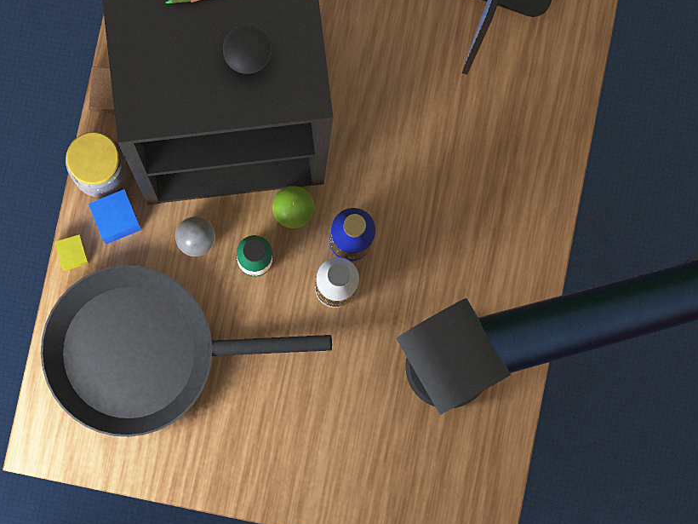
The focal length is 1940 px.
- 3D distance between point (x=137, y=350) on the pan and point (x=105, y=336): 0.05 metres.
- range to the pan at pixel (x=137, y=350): 2.74 metres.
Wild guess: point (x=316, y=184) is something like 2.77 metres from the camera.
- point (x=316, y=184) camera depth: 2.78 metres.
